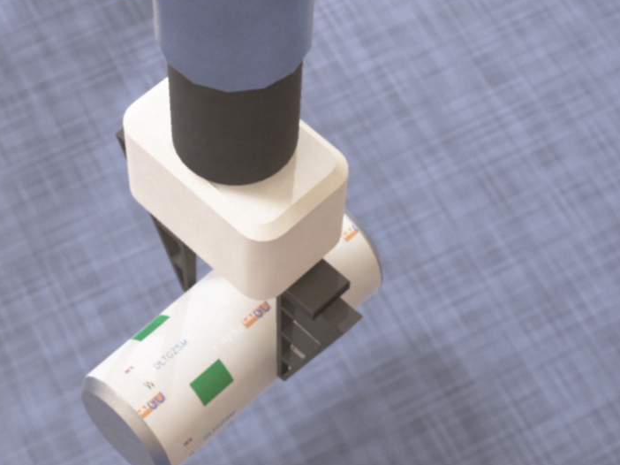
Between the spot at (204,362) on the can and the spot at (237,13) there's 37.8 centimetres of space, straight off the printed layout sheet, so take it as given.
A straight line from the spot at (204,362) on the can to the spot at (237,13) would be 37.8 centimetres long.
